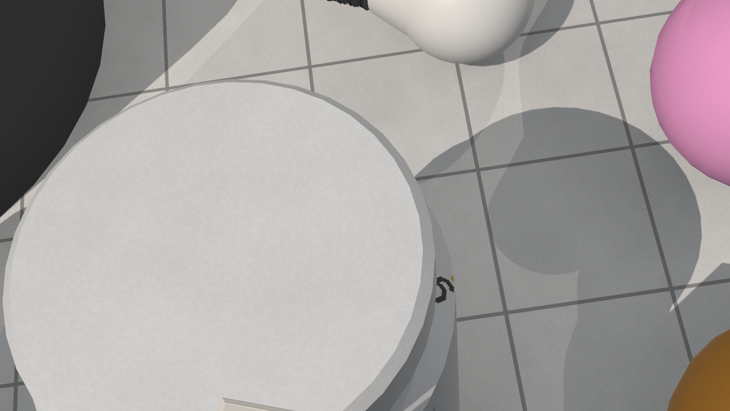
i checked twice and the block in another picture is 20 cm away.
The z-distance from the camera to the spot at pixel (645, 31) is 36.3 cm.
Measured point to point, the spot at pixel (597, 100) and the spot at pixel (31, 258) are 21.5 cm apart.
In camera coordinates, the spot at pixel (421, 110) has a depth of 35.6 cm.
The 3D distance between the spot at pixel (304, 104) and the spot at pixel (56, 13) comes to 16.6 cm.
